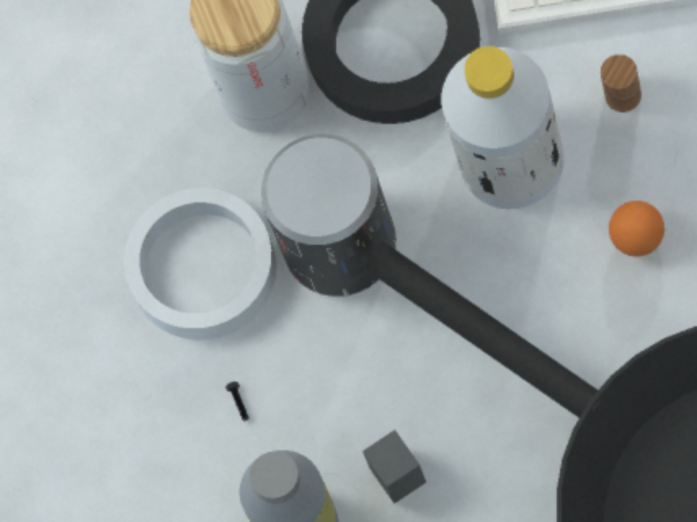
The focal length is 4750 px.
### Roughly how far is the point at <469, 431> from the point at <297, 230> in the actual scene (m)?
0.18

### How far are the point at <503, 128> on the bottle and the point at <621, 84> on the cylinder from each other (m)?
0.12

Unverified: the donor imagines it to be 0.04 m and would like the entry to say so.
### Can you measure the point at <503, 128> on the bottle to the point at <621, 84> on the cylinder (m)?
0.12

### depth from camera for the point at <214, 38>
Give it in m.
2.98

